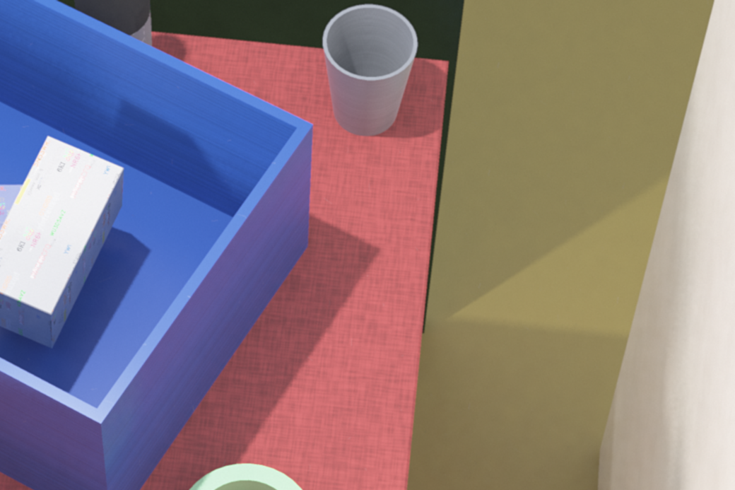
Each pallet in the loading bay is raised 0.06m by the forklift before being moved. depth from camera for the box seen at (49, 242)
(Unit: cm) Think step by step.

Physical size ≈ 15.0 cm
Opposite edges: (6, 328), (91, 155)
Size in the image = √((91 − 6)² + (328 − 155)²) = 193 px
Focal length ≈ 2550 px
Distance = focal length × physical size ÷ size in the image = 2550 × 15.0 ÷ 193 = 198.2 cm
